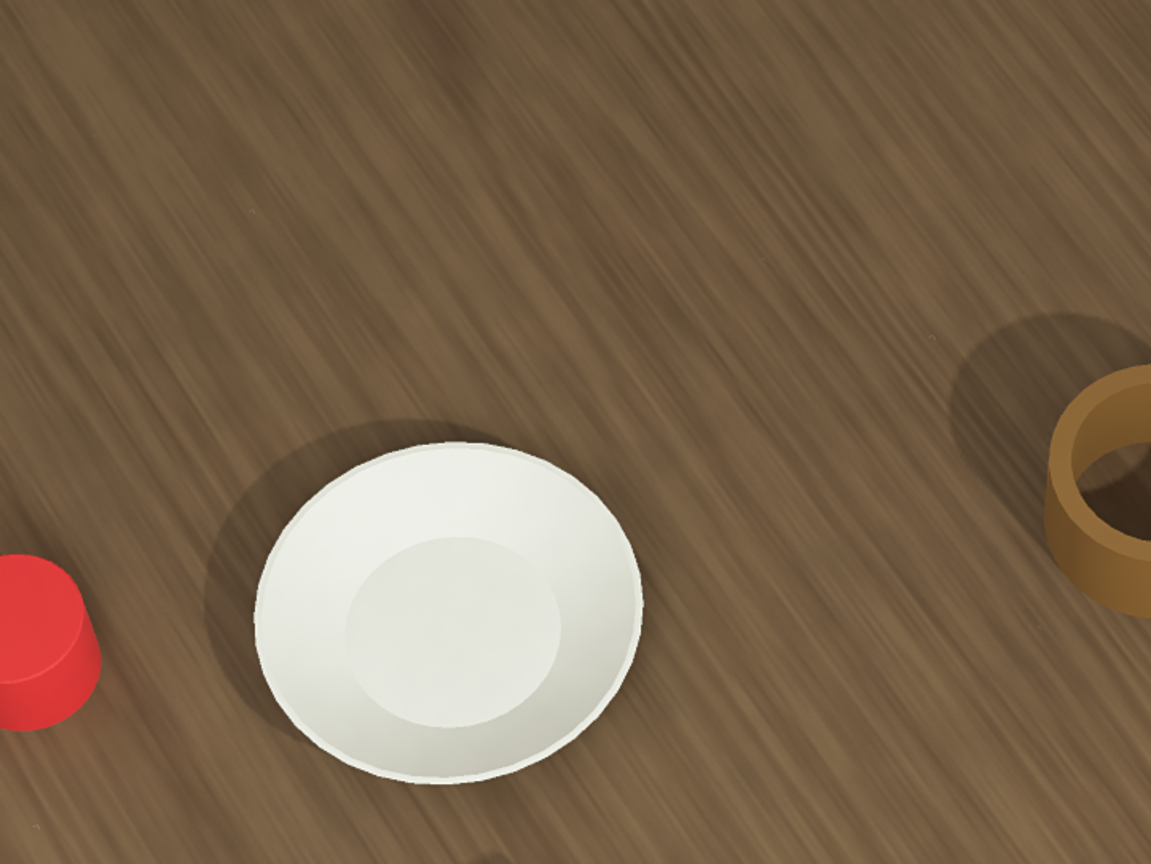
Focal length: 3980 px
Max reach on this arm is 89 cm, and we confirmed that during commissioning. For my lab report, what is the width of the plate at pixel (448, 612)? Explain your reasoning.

Depth ≈ 162.1 cm
Endpoints: (255, 612), (641, 612)
Apparent span = 641 - 255 = 386 px
Real span = depth × apparent span / focal length = 162.1 × 386 / 3980 = 15.7 cm
